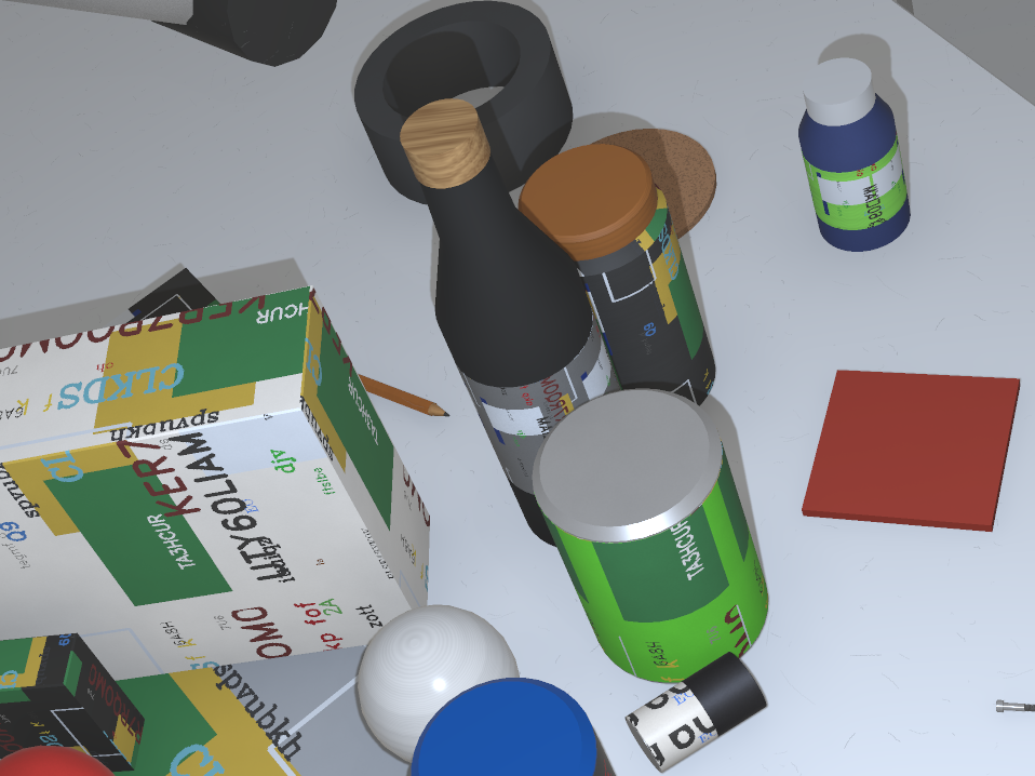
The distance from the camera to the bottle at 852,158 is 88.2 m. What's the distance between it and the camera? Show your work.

88.2 m can't be right, so I'll go by the picture.
Actual span ≈ 4.1 cm
Edge pixels: (805, 164), (898, 145)
Span in the image = √((898 − 805)² + (164 − 145)²) = 95 px
Focal length ≈ 1950 px
Depth = focal length × actual span ÷ span in the image = 1950 × 4.1 ÷ 95 = 84.2 cm
